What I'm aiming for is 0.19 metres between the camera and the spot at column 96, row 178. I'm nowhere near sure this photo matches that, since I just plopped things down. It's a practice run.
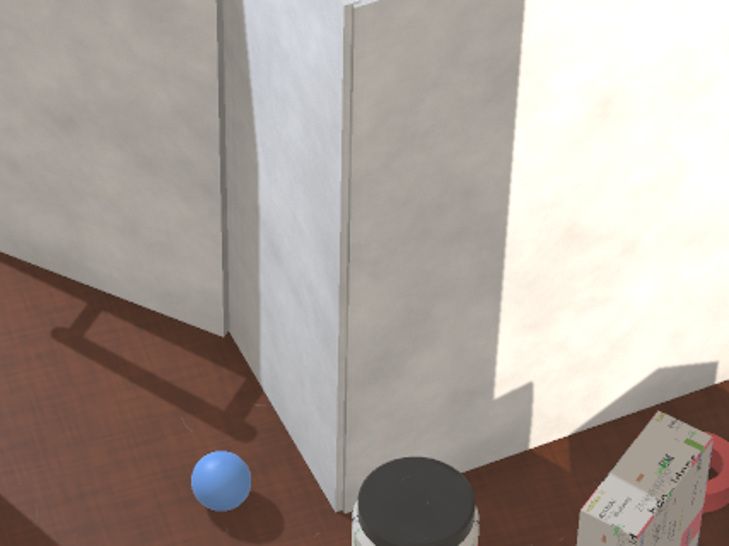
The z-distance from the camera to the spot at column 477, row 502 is 2.18 metres.
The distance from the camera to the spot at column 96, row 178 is 2.21 metres.
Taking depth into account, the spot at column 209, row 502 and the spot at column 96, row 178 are 0.24 metres apart.
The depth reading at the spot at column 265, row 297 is 2.17 metres.
